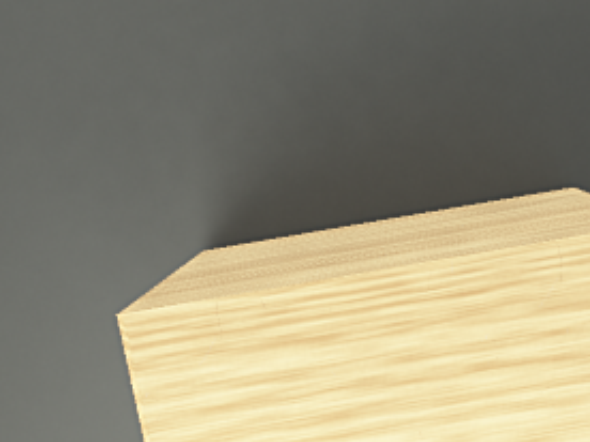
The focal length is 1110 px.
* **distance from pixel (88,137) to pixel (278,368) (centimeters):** 10.1
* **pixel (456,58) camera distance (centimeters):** 24.3
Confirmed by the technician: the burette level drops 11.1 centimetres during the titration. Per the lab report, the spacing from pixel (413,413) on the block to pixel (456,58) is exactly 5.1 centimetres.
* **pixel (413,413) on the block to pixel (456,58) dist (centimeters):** 5.1
